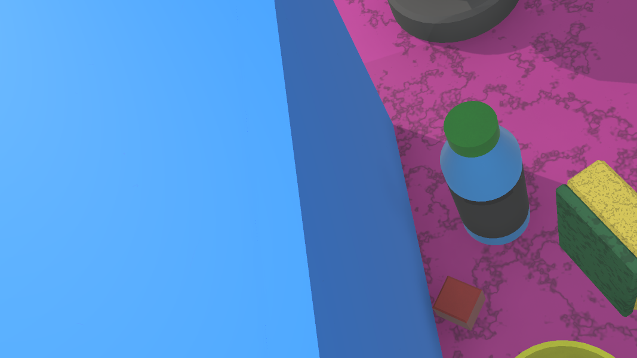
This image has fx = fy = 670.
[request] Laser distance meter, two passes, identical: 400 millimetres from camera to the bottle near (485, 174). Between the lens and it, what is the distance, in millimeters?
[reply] 400
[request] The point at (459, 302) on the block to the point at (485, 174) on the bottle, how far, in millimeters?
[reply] 105
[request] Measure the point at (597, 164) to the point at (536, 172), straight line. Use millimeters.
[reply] 169
